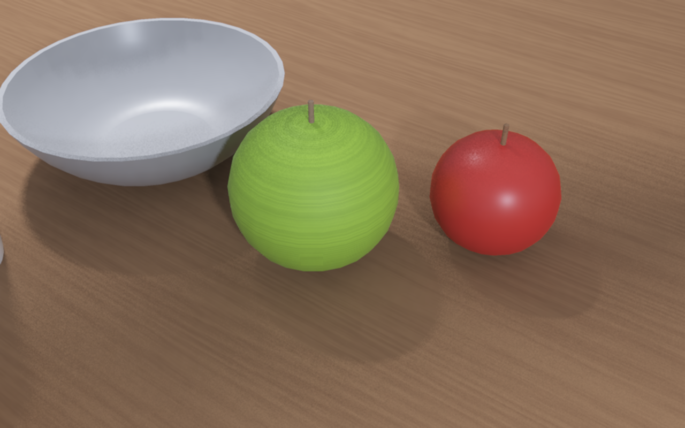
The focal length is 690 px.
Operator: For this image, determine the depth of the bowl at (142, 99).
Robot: Around 0.434 metres.
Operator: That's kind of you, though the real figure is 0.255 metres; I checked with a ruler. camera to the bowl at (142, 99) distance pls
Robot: It's 0.255 metres, as stated.
